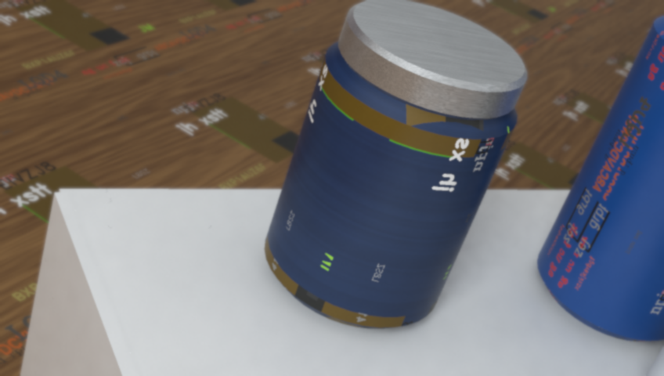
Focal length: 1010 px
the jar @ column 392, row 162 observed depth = 0.369 meters
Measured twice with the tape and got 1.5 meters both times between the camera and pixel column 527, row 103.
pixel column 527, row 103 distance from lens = 1.5 meters
